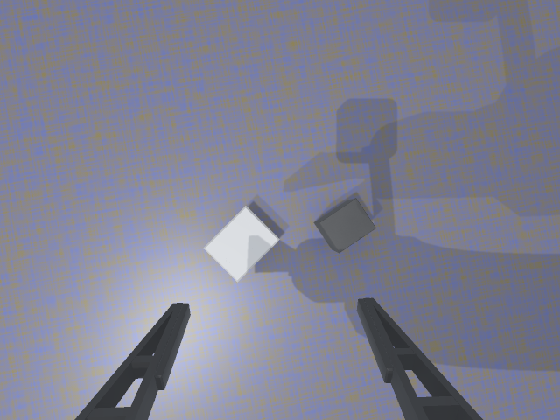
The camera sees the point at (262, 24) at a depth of 25.1 cm.
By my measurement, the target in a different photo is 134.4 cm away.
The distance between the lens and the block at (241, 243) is 22.5 cm.
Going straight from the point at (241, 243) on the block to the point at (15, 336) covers 19.2 cm.
